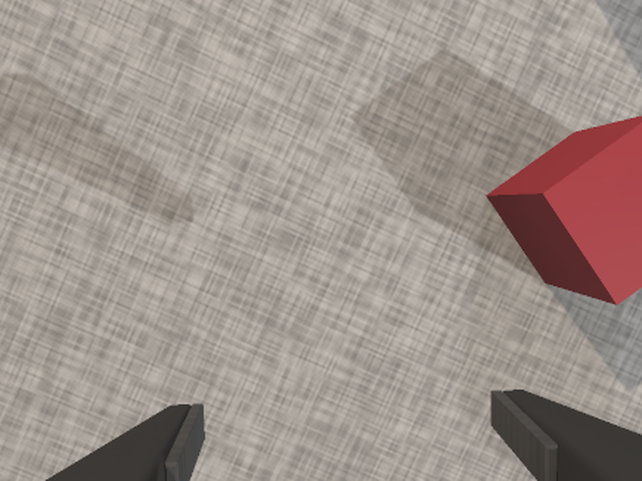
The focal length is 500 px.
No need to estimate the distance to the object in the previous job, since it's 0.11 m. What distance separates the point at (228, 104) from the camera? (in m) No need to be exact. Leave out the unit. 0.16
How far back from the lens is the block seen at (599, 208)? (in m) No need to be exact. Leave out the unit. 0.14
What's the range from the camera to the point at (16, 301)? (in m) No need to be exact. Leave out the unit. 0.16
